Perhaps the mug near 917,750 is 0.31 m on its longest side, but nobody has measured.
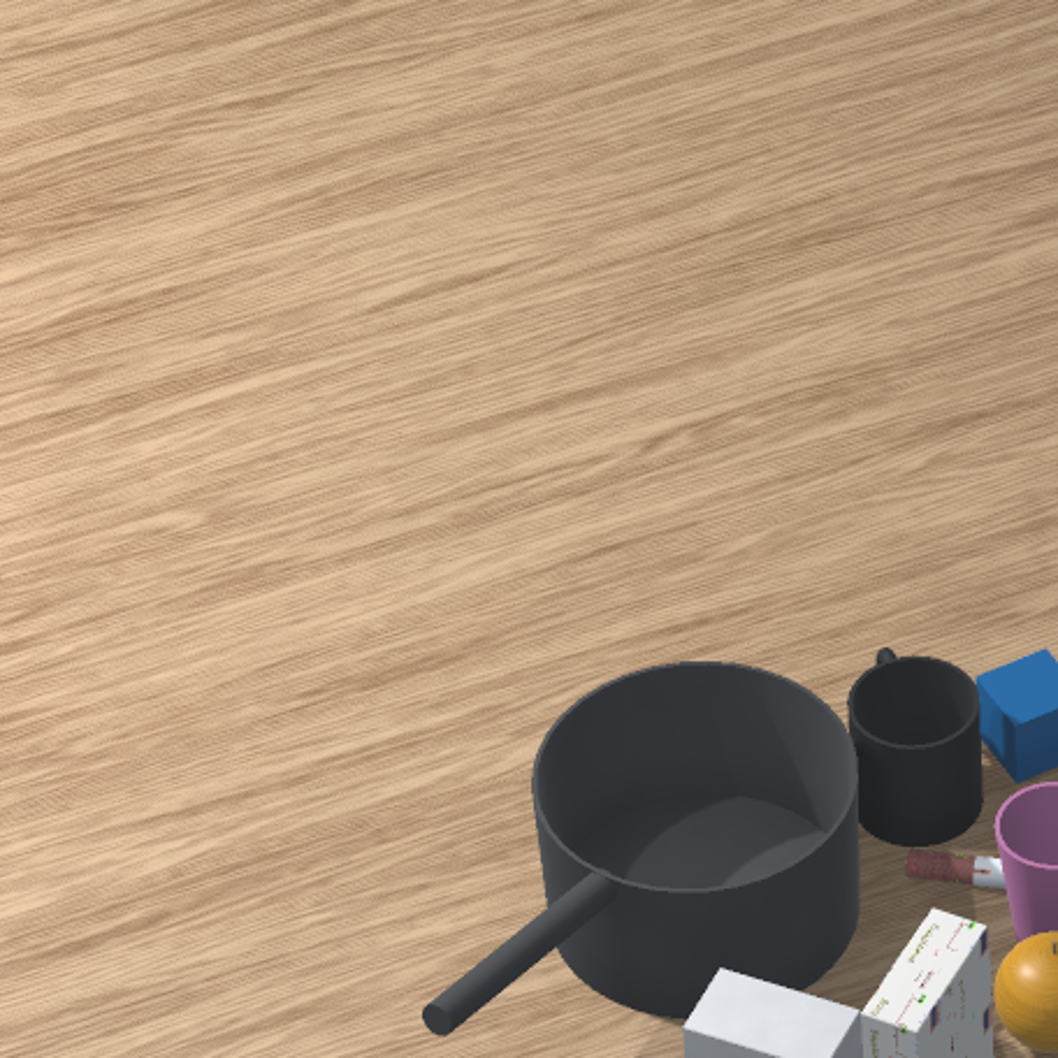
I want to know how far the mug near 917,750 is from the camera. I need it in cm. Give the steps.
Physical span ≈ 11.9 cm
Opposite edges: (911, 656), (918, 846)
Span in the image = √((918 - 911)² + (846 - 656)²) = 190 px
Focal length ≈ 8080 px
Distance = focal length × physical span / span in the image = 8080 × 11.9 / 190 = 506.1 cm
